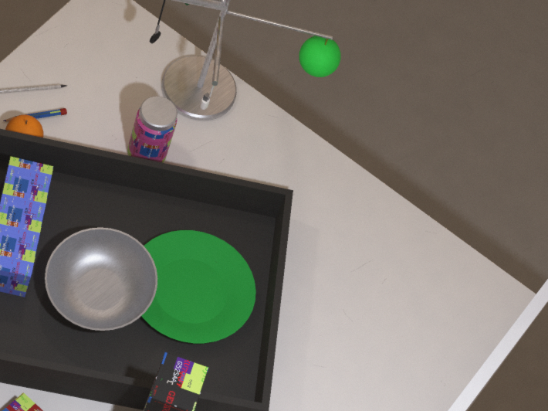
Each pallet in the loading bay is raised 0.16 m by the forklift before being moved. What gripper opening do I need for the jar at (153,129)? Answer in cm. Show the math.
Depth: about 278.2 cm
Opposite edges: (135, 123), (173, 133)
Apparent size = sqrt((173 - 135)^2 + (133 - 123)^2) = 39 px
Focal length: about 1740 px
Physical size = depth * apparent size / focal length = 278.2 * 39 / 1740 = 6.2 cm
